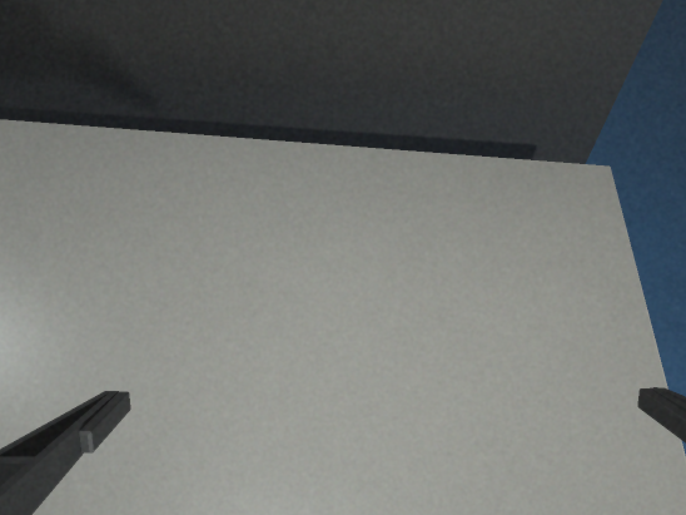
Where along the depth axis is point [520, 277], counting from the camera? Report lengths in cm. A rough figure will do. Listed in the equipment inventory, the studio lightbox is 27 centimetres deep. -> about 30 centimetres
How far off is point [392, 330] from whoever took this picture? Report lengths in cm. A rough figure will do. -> about 28 centimetres
